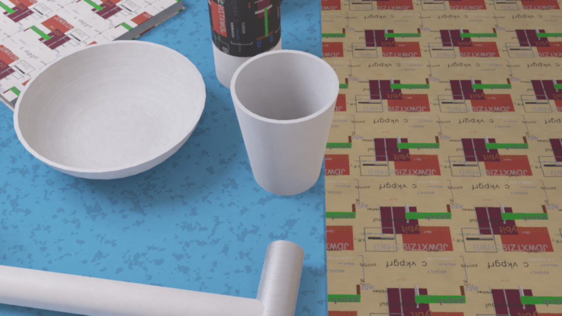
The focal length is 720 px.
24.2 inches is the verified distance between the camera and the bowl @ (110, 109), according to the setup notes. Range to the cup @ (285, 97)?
Depth: 21.8 inches.
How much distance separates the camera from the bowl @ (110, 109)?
That's 24.2 inches.
